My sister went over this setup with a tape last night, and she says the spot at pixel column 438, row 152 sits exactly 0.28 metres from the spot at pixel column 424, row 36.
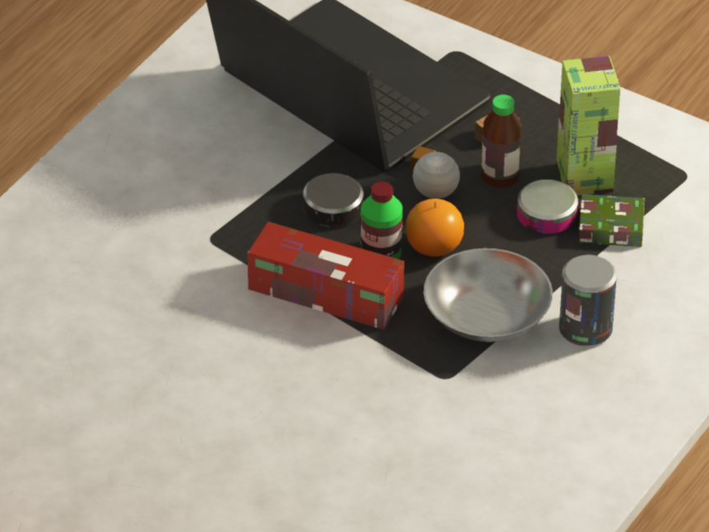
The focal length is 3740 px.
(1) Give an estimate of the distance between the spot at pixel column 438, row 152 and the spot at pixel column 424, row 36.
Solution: A string stretched from the spot at pixel column 438, row 152 to the spot at pixel column 424, row 36 would measure 0.28 metres.
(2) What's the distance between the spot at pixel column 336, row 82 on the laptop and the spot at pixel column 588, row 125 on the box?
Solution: The vector from the spot at pixel column 336, row 82 on the laptop to the spot at pixel column 588, row 125 on the box has a length of 0.3 metres.
